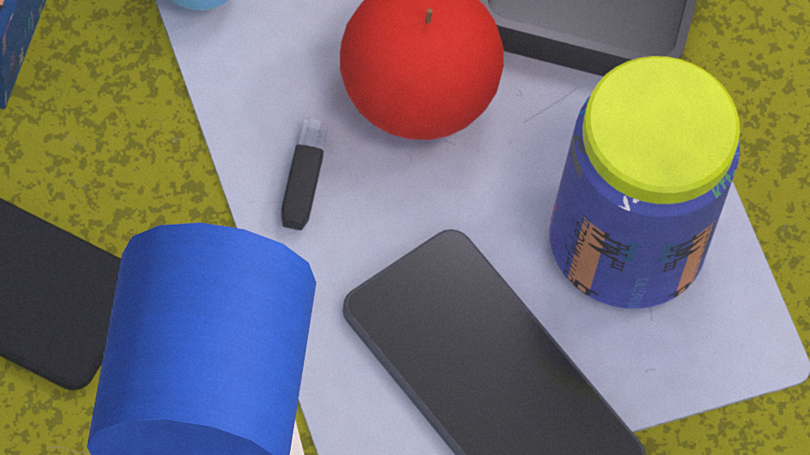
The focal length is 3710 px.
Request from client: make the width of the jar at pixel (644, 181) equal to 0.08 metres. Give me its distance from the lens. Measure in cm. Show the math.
Real span ≈ 7.3 cm
Edges: (567, 155), (721, 208)
Span in pixels = sqrt((721 - 567)^2 + (208 - 155)^2) = 163 px
Distance = focal length * real span / span in pixels = 3710 * 7.3 / 163 = 166.2 cm
